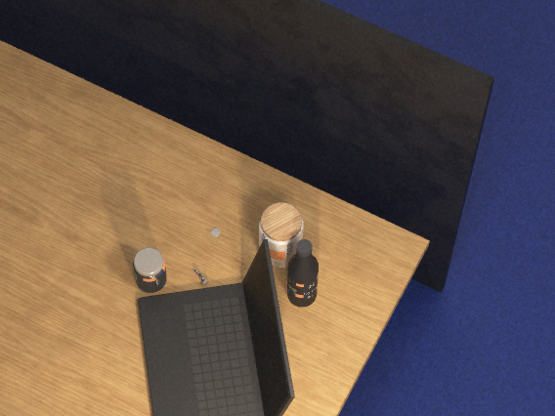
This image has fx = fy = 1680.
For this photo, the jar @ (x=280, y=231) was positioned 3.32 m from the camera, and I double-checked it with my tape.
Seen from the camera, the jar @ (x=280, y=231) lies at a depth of 3.32 m.
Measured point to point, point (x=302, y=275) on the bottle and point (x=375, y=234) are 0.27 m apart.
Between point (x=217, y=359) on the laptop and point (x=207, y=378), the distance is 0.04 m.
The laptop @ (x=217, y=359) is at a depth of 3.34 m.
